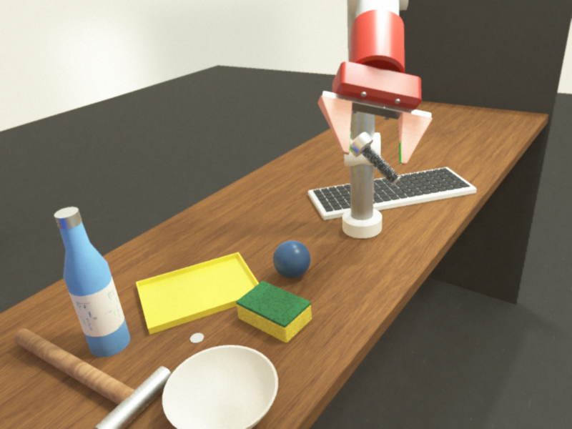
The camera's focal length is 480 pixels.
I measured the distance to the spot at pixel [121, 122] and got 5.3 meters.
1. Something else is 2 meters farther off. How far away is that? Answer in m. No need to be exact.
It works out to 7.3 meters.
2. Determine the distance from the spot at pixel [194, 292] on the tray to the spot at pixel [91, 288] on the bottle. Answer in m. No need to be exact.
The direct distance between the spot at pixel [194, 292] on the tray and the spot at pixel [91, 288] on the bottle works out to 0.25 meters.
